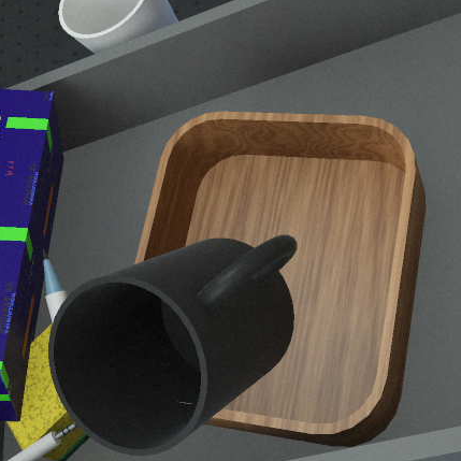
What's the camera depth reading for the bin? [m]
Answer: 0.472 metres
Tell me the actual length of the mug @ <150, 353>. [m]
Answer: 0.126 metres
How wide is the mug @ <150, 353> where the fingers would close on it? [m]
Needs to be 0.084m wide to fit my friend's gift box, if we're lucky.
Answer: 0.076 metres
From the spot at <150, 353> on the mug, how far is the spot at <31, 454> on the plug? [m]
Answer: 0.101 metres
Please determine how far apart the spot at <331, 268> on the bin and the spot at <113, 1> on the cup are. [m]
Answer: 0.276 metres
